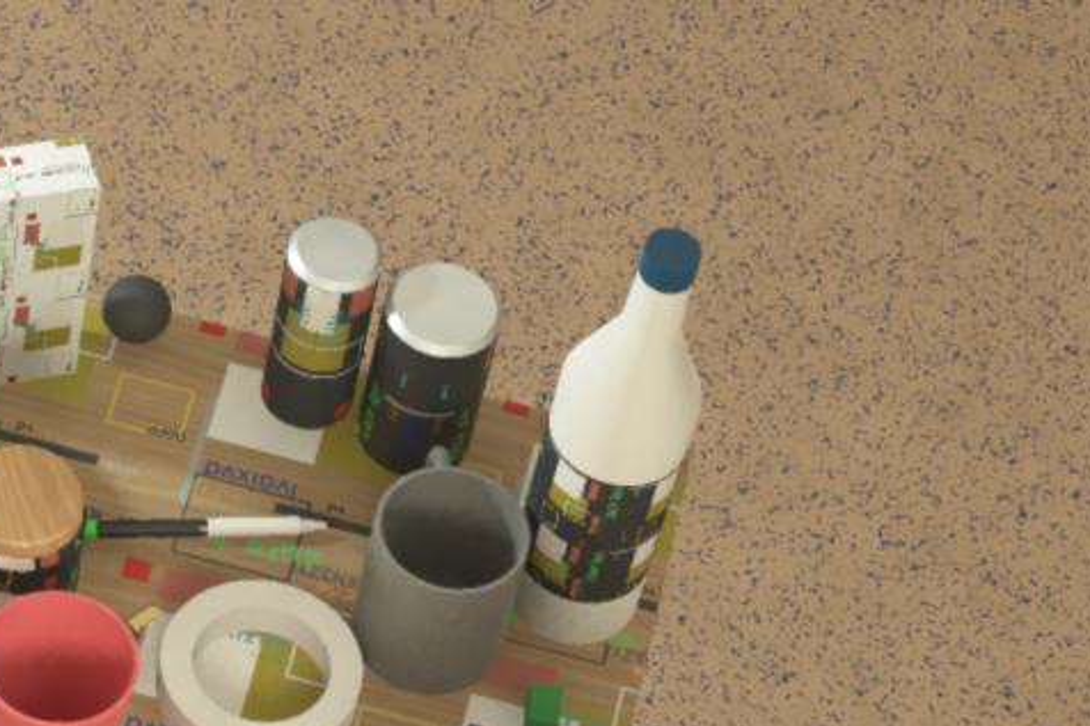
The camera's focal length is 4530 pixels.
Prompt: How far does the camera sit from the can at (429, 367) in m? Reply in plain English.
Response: Around 2.48 m.

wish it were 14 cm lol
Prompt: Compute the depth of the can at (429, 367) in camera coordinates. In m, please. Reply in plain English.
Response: The can at (429, 367) sits about 2.48 m away.

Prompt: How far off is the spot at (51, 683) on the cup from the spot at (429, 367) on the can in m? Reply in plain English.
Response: It comes to 0.27 m.

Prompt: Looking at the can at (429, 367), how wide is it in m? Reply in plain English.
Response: roughly 0.06 m

